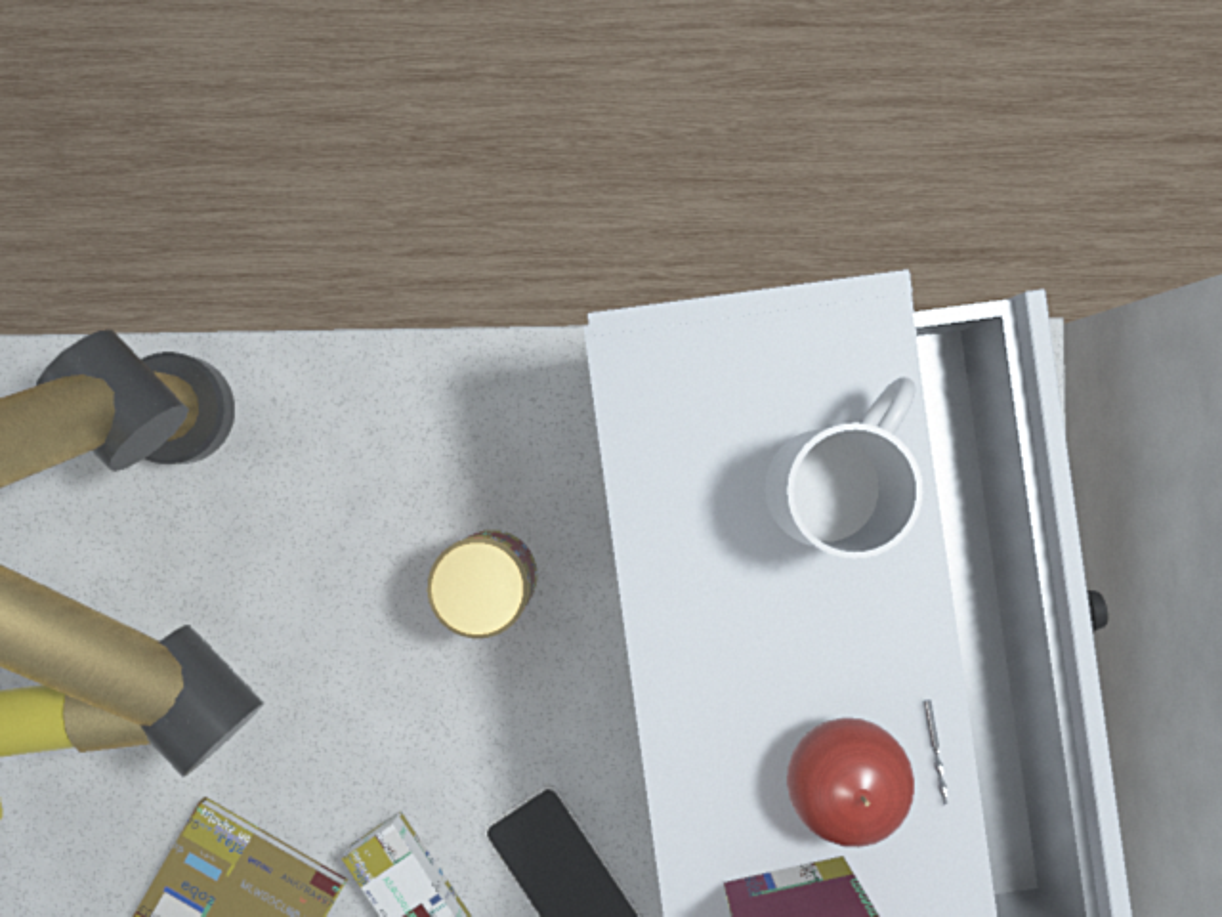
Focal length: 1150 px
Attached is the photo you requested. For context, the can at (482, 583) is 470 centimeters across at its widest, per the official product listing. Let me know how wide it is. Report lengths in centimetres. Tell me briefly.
Roughly 7.7 centimeters. The 470 centimeters figure must have the wrong number or unit.
